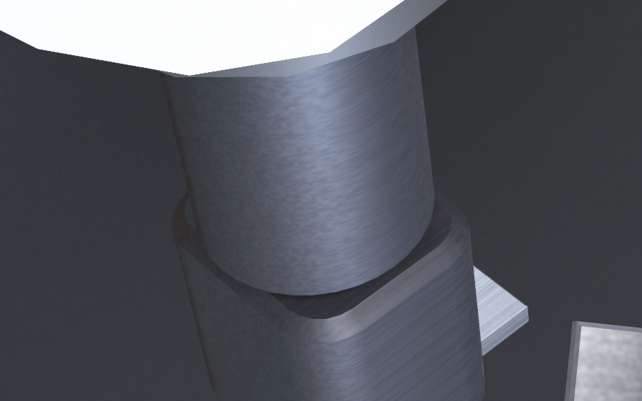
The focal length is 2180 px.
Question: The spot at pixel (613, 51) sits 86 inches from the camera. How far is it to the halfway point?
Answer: 43 inches

